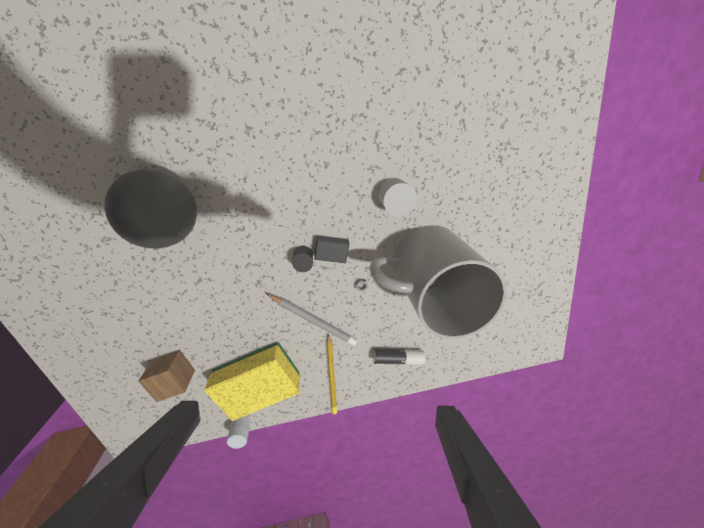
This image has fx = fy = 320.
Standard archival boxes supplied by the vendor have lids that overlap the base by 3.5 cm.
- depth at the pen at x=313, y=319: 36.9 cm
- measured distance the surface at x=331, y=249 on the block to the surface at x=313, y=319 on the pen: 9.2 cm
